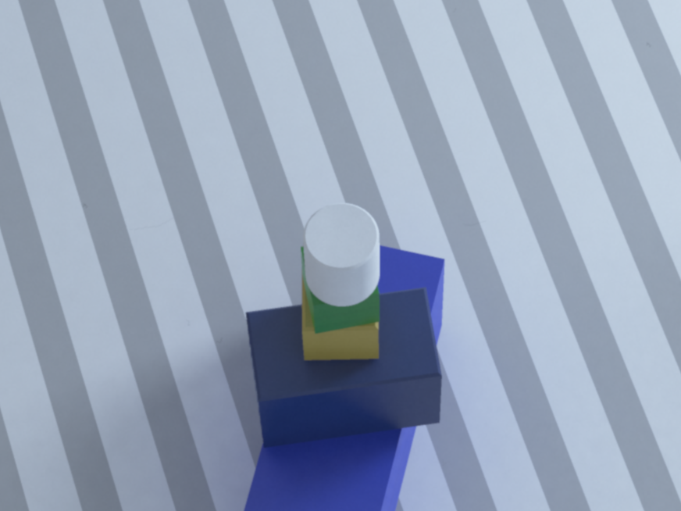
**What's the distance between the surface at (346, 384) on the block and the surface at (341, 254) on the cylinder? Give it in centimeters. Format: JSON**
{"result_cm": 10.3}

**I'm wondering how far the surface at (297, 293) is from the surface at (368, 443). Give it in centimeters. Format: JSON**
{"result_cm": 14.7}

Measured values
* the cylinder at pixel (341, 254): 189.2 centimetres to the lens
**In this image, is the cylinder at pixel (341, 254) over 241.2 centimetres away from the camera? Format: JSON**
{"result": false}

